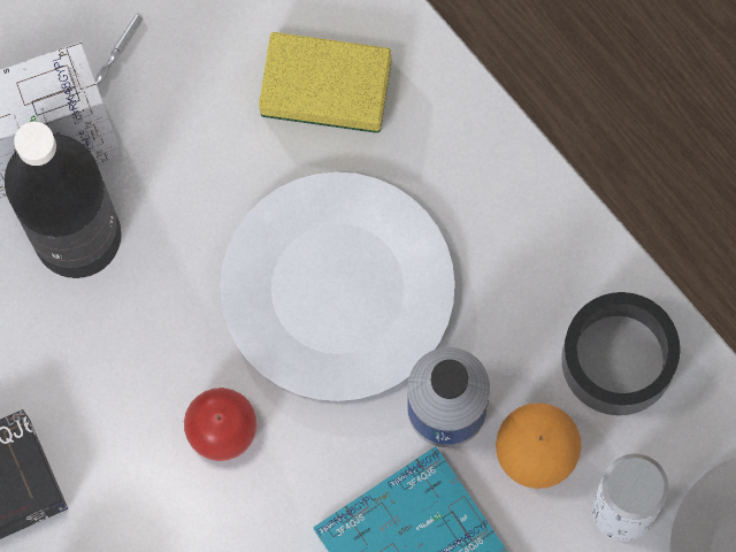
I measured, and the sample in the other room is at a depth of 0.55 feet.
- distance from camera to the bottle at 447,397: 7.7 feet
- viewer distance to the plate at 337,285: 8.1 feet
